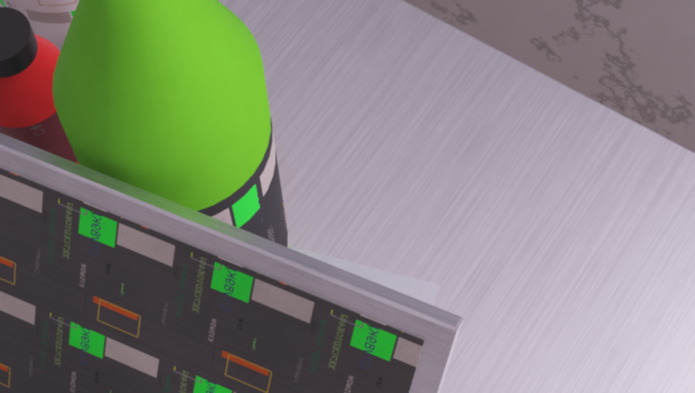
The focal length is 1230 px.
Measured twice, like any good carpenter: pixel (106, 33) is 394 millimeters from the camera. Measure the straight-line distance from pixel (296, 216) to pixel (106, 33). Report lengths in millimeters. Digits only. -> 245
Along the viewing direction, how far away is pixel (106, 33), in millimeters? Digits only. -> 394
